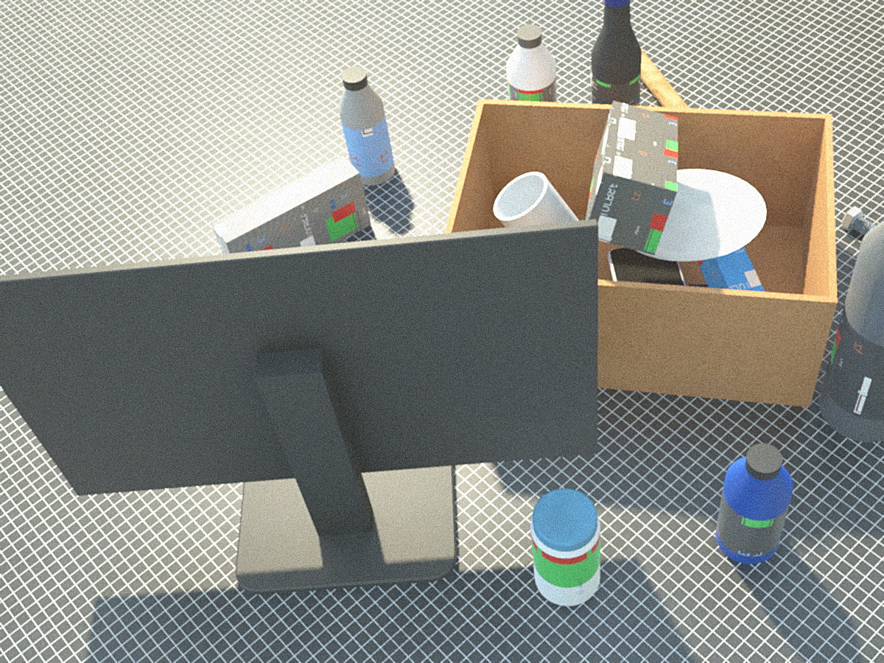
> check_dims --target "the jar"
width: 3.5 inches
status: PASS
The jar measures 3.5 inches across.
